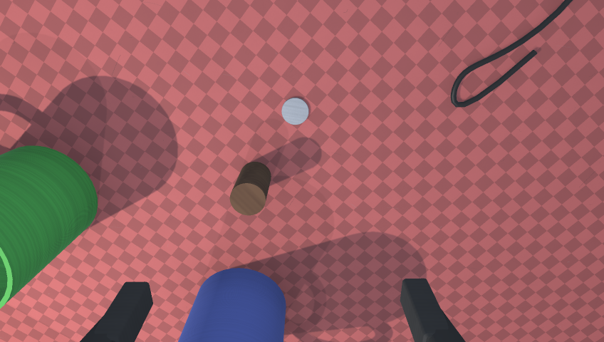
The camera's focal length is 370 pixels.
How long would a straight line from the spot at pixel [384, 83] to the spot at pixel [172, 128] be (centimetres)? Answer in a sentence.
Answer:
My estimate is 16.4 cm.
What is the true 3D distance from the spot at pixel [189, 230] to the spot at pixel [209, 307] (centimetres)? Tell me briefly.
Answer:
approx 6.7 cm
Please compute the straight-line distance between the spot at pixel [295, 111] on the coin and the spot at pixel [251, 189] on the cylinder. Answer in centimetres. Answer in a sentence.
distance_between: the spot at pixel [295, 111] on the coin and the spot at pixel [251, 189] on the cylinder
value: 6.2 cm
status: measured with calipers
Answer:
No need to estimate: it's 6.2 cm.
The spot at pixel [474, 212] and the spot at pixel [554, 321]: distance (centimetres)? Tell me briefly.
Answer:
Straight line: 13.7 cm.
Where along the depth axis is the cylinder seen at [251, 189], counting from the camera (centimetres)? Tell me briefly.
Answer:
Depth: 23.5 cm.
